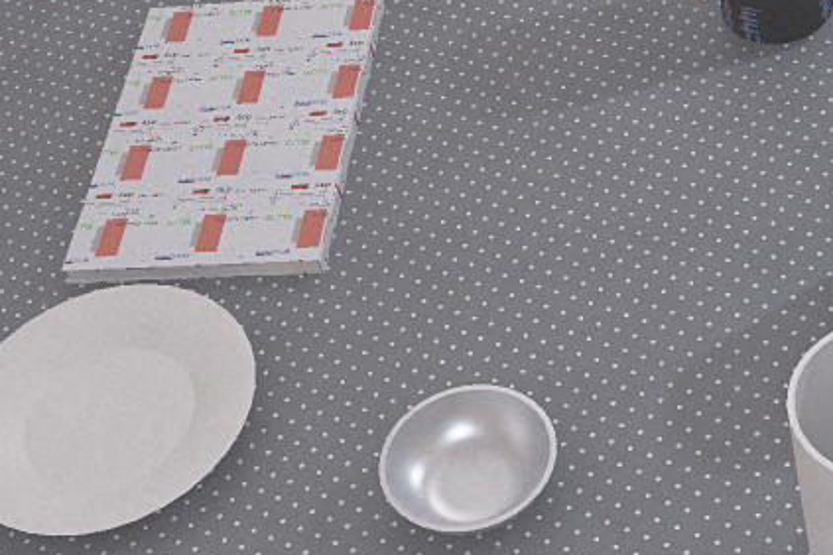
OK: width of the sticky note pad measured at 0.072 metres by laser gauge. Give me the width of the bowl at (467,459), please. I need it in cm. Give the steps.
Distance from the camera: about 106.1 cm
Edge pixels: (409, 518), (529, 398)
Size in pixels = sqrt((529 - 409)^2 + (518 - 398)^2) = 170 px
Focal length: about 2180 px
Physical size = distance from the camera * size in pixels / focal length = 106.1 * 170 / 2180 = 8.3 cm
